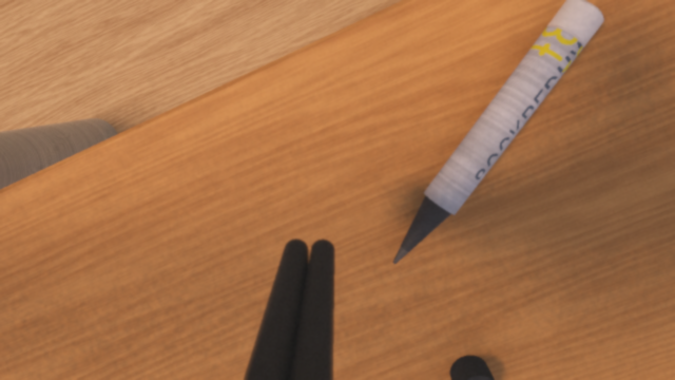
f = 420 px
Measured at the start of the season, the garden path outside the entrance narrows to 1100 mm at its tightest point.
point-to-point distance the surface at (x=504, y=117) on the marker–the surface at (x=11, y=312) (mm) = 255
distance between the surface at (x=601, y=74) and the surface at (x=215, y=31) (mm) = 725
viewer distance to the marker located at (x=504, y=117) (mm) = 171
